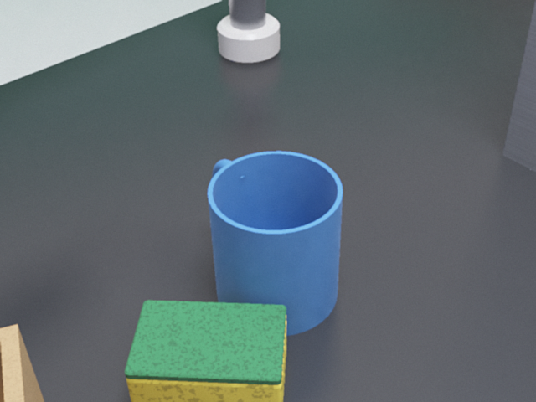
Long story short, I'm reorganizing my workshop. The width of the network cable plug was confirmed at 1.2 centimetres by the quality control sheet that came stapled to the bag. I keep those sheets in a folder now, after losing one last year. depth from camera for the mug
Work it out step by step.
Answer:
Actual span ≈ 8.4 cm
Edge pixels: (213, 243), (339, 243)
Span in the image = 339 − 213 = 126 px
Focal length ≈ 730 px
Depth = focal length × actual span ÷ span in the image = 730 × 8.4 ÷ 126 = 48.7 cm
